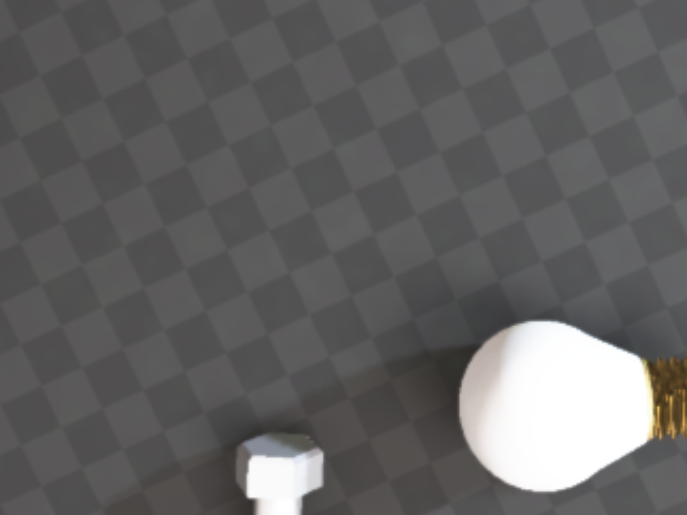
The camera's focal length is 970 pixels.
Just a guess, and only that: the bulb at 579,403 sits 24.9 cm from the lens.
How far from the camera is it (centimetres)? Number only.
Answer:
27.9
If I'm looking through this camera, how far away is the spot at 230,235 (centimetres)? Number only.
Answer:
33.8
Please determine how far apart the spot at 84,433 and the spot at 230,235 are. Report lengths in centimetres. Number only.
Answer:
8.7
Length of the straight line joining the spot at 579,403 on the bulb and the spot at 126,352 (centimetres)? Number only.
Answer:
15.9
